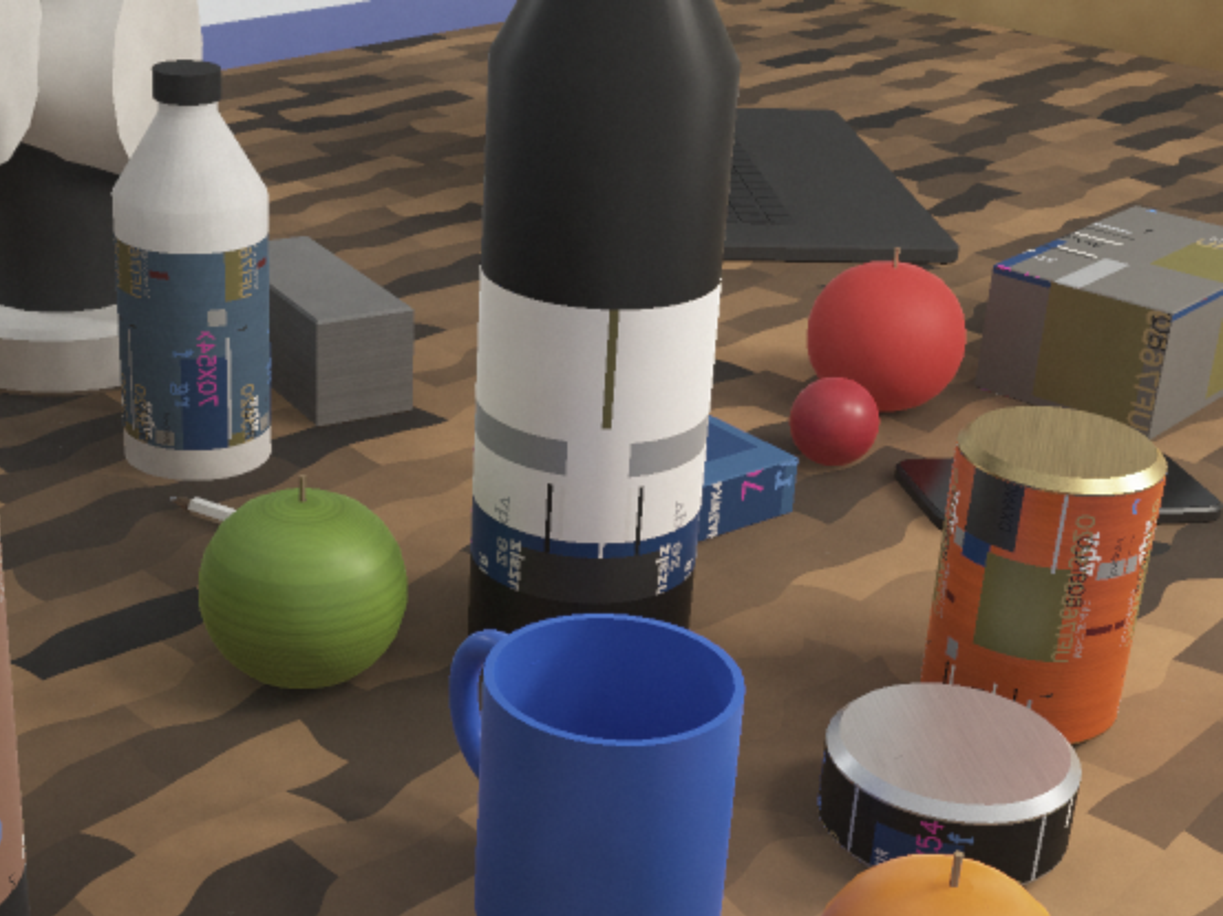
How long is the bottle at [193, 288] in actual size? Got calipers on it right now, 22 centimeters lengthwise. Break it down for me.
Actual size = 22.0 cm (as stated)
There's nothing to calculate: the length is 22.0 cm.
